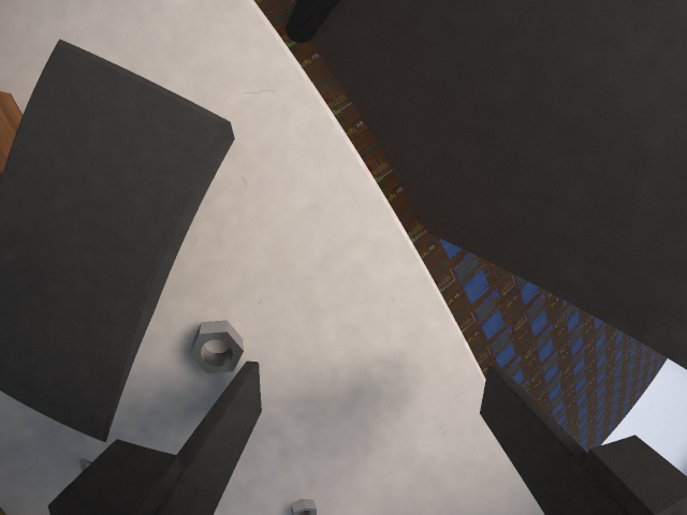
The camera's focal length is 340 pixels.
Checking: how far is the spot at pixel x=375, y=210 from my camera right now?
11.7 centimetres
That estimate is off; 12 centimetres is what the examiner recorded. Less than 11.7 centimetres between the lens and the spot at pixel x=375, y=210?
no
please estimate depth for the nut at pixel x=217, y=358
11.5 centimetres
